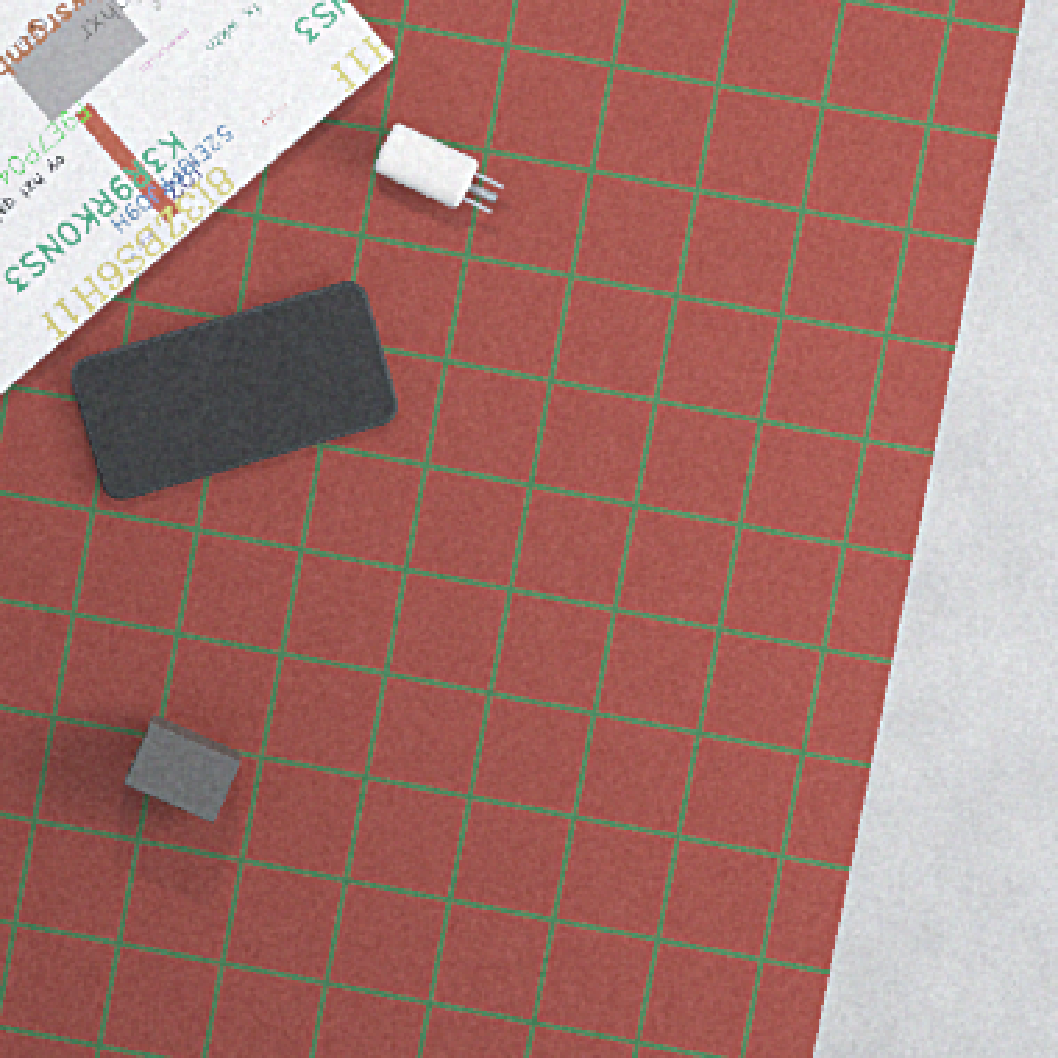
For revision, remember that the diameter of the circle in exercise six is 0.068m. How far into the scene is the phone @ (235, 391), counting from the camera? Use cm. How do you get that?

Actual size: about 14.5 cm
Edge pixels: (86, 434), (380, 348)
Size in the image = sqrt((380 - 86)^2 + (434 - 348)^2) = 306 px
Focal length: about 5060 px
Depth = focal length * actual size / size in the image = 5060 * 14.5 / 306 = 239.8 cm
